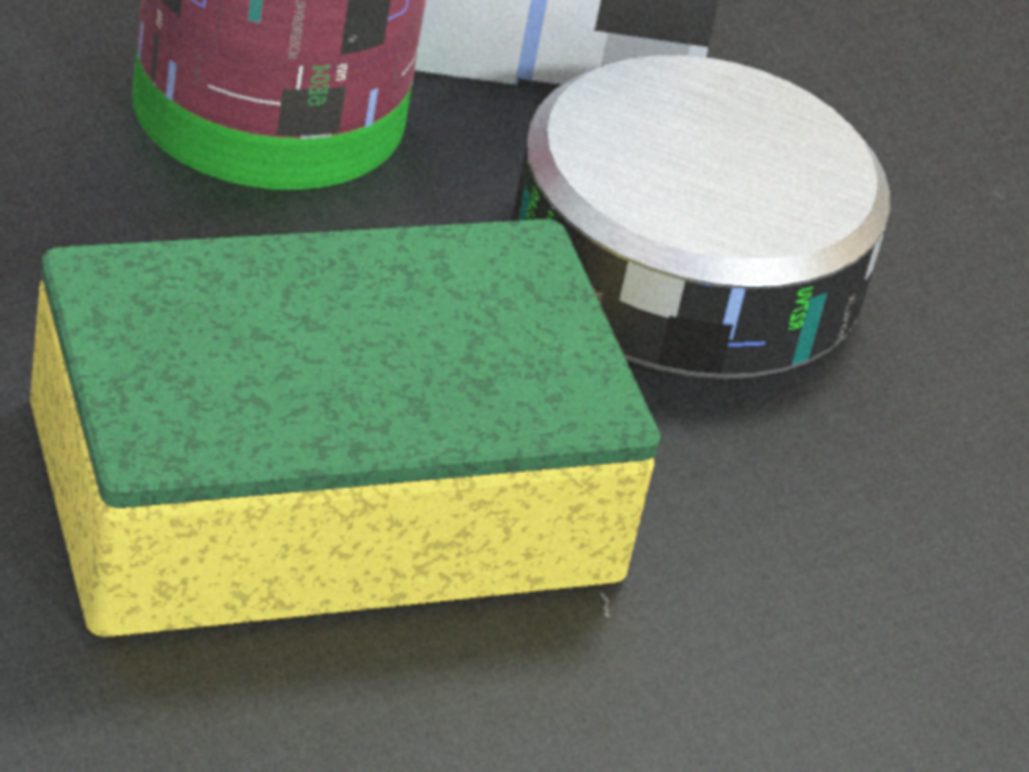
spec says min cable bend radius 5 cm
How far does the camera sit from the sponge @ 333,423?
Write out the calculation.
Real size ~ 12.0 cm
Endpoints: (43, 446), (635, 383)
Size in pixels = sqrt((635 - 43)**2 + (446 - 383)**2) = 595 px
Focal length ~ 3080 px
Depth = focal length * real size / size in pixels = 3080 * 12.0 / 595 = 62.1 cm
